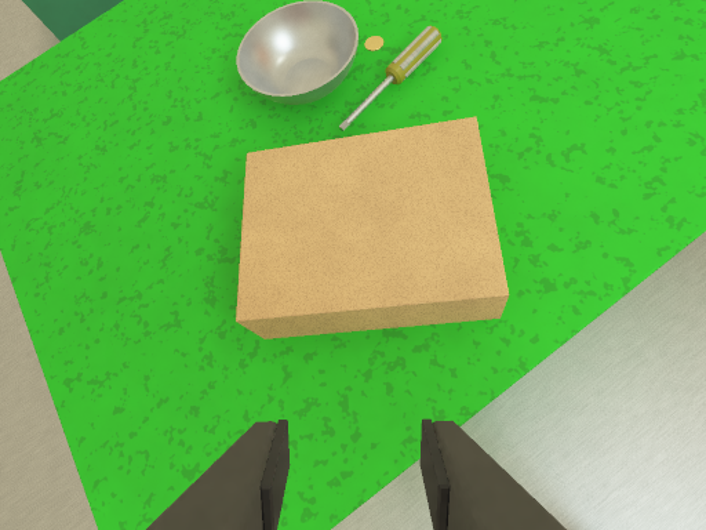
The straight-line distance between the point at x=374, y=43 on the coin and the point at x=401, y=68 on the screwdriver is 7.6 centimetres.
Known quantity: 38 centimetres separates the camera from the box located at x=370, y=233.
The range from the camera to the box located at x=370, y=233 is 38 centimetres.
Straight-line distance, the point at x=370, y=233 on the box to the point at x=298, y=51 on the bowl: 31 centimetres.
